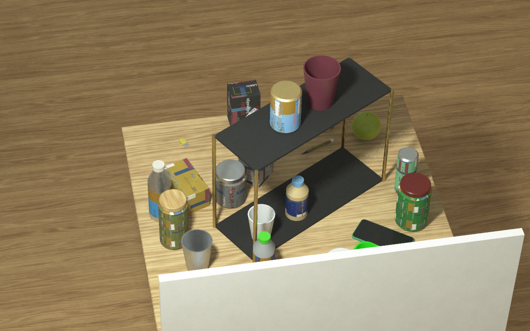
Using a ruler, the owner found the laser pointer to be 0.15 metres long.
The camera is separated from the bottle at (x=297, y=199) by 3.94 metres.
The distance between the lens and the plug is 4.19 metres.
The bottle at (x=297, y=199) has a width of 0.05 metres.
